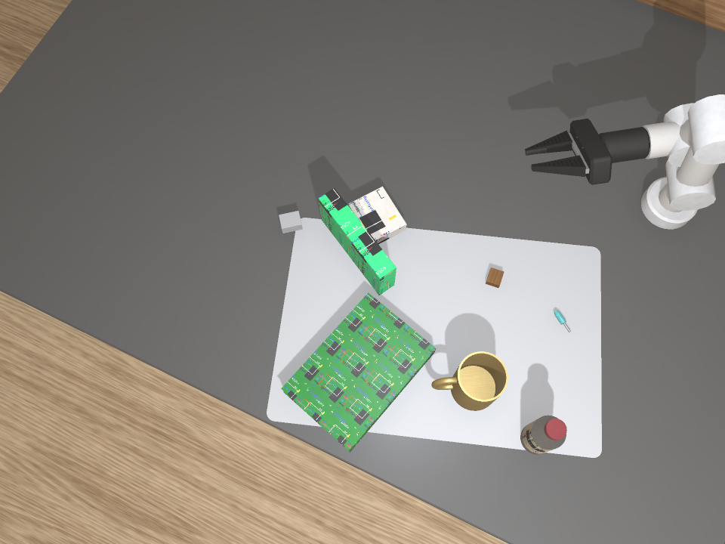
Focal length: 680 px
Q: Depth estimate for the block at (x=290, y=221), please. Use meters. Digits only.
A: 1.219
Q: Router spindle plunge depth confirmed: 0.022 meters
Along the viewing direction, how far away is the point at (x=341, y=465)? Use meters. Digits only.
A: 1.792
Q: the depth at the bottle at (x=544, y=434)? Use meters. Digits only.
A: 1.003
